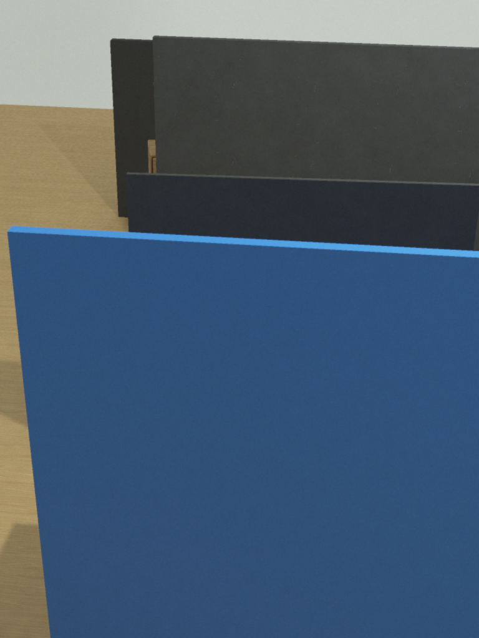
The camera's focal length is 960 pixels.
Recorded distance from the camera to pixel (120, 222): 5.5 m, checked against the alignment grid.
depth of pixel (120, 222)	5.5 m
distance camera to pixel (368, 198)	1.92 m
